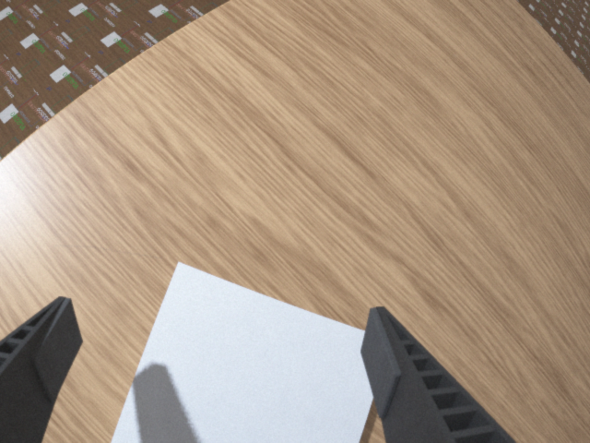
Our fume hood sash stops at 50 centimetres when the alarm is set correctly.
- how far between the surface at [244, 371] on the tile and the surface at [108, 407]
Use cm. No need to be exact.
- 6 centimetres
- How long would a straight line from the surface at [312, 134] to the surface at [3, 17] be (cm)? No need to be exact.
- 143 centimetres
